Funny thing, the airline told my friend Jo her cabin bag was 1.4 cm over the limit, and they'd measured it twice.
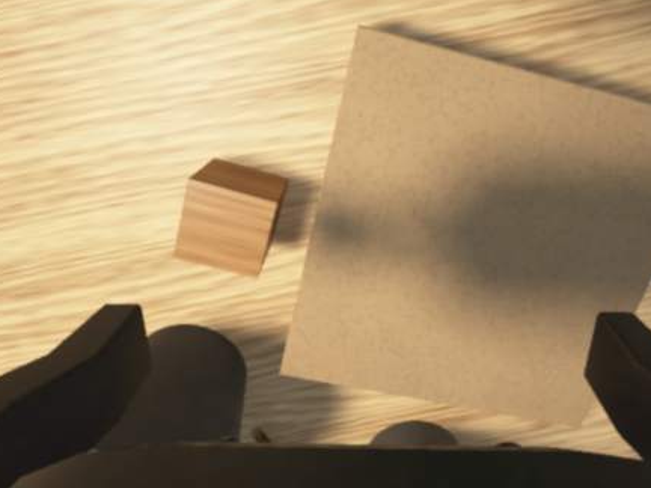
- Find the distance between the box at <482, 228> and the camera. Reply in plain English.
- That's 18.9 cm.
